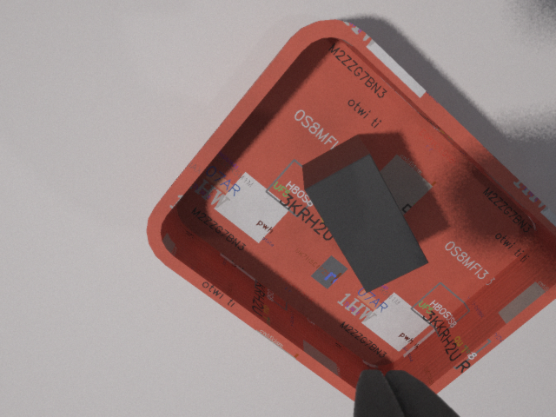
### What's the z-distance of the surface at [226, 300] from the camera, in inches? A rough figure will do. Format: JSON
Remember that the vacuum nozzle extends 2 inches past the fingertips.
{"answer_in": 9}

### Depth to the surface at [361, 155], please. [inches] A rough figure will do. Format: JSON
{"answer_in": 8}

